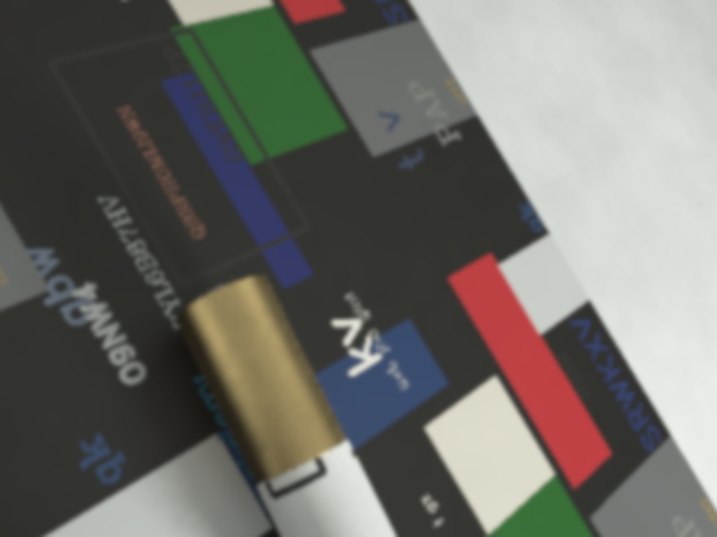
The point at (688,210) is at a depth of 31cm.
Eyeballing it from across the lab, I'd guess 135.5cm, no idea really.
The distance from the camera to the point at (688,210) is 31cm.
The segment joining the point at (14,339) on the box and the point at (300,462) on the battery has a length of 5.3cm.
